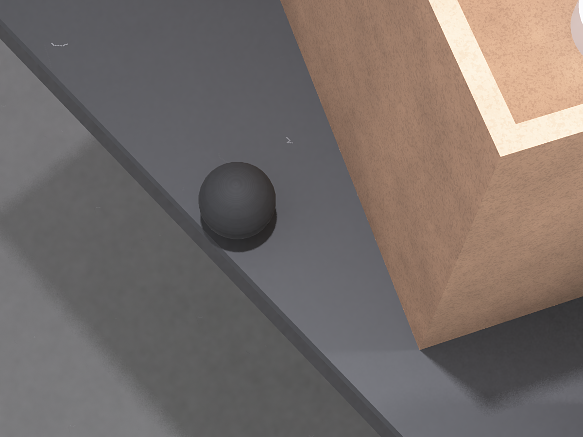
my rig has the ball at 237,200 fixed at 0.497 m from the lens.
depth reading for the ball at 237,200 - 0.497 m
